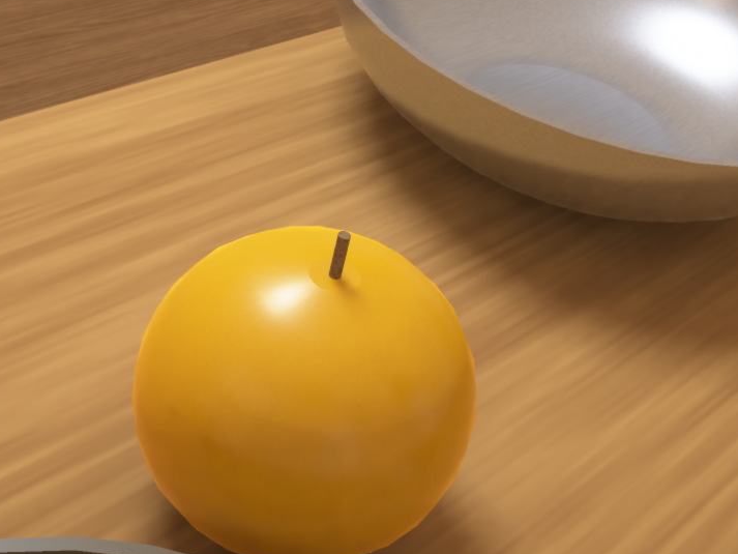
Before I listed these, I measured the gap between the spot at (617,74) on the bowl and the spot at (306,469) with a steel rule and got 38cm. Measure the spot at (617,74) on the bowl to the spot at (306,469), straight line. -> Based on your figure, 38cm.
